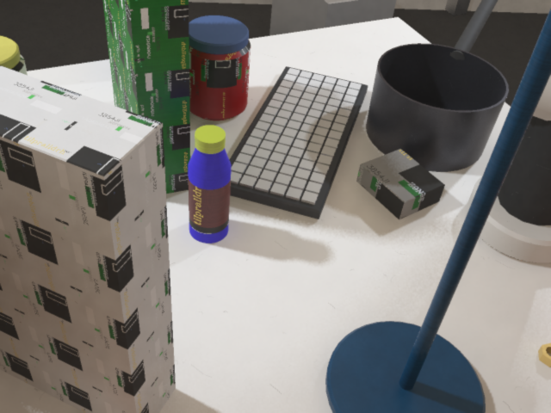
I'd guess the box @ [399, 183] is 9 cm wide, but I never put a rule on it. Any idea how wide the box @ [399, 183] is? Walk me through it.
Depth ≈ 74.7 cm
Edge pixels: (374, 159), (427, 207)
Size in pixels = √((427 - 374)² + (207 - 159)²) = 72 px
Focal length ≈ 610 px
True size = depth · size in pixels / focal length = 74.7 · 72 / 610 = 8.8 cm
